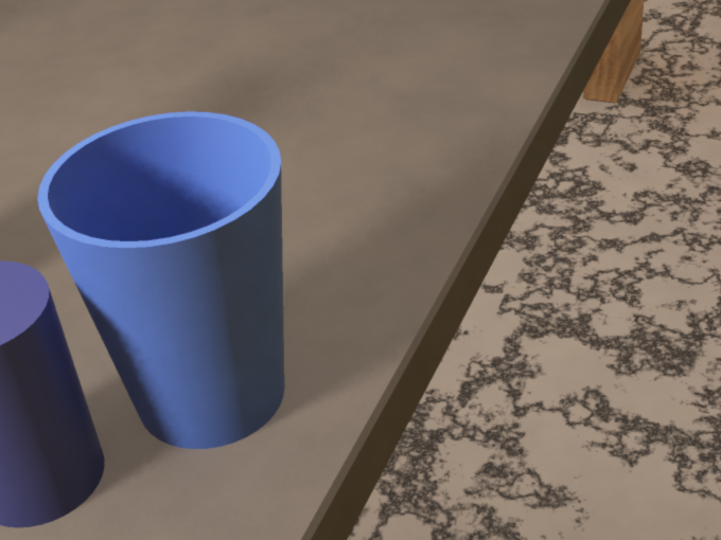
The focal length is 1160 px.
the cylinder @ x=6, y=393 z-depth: 13.4 inches
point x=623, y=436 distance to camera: 50.6 inches
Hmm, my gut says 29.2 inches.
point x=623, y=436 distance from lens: 50.6 inches
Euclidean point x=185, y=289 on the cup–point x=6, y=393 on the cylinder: 2.4 inches
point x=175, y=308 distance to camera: 13.6 inches
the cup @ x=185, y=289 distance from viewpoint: 13.4 inches
